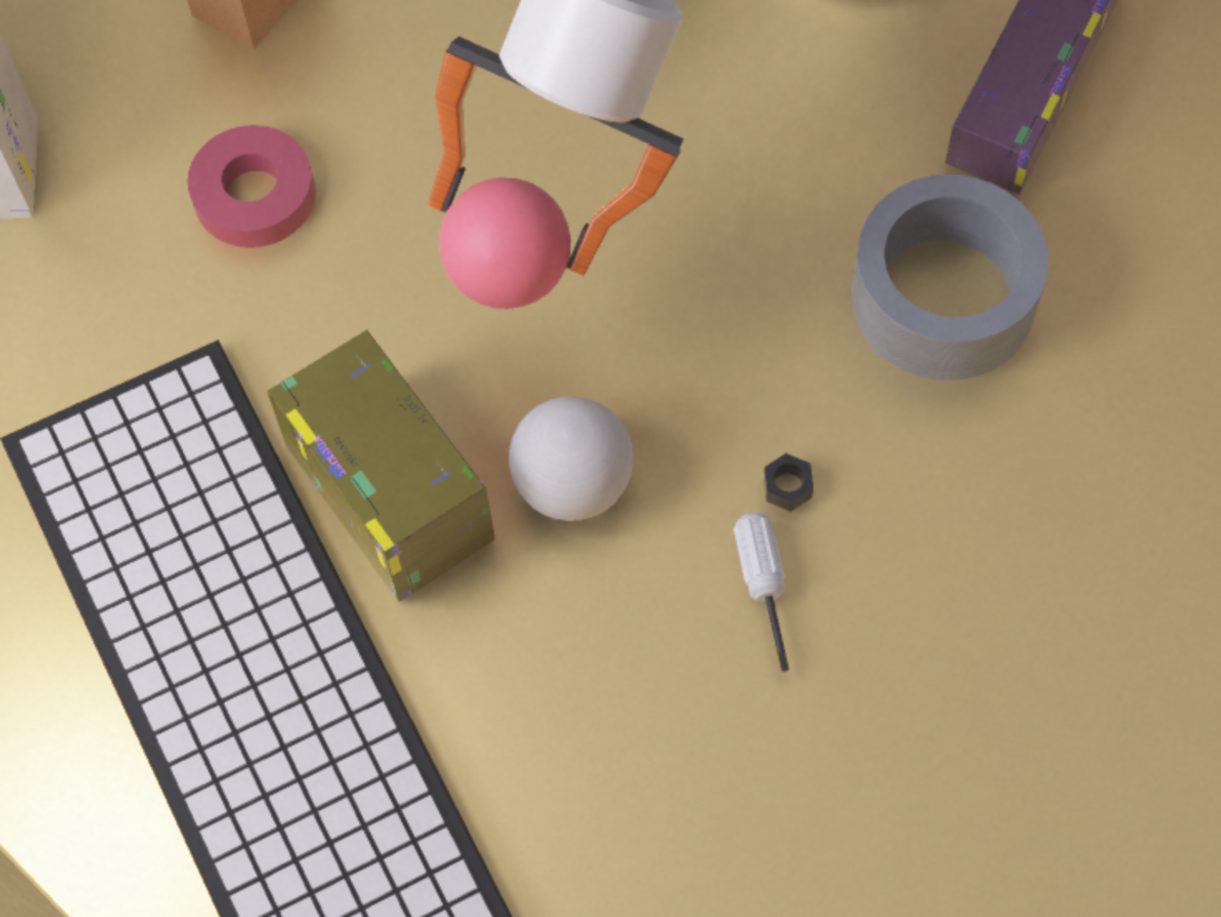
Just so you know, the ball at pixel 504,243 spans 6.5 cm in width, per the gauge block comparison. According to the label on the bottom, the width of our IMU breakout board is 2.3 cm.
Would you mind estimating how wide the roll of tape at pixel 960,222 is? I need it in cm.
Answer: 10.3 cm
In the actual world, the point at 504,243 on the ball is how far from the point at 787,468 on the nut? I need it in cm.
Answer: 22.3 cm
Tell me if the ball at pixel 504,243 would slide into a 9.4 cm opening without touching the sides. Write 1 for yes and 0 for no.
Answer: 1
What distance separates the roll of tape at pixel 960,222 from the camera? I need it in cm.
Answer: 133.5 cm
